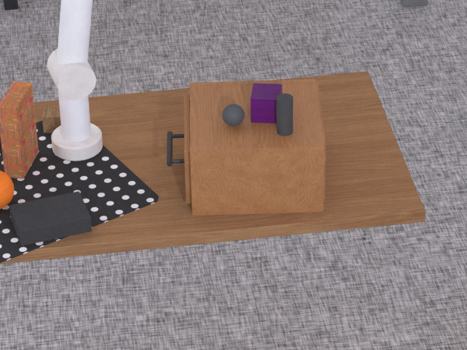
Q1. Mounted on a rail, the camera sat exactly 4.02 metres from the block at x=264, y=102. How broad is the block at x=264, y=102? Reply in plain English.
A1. 0.06 metres

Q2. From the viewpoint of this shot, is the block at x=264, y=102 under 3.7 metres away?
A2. no

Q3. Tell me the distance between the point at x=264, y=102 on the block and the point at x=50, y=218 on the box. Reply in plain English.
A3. Straight line: 0.58 metres.

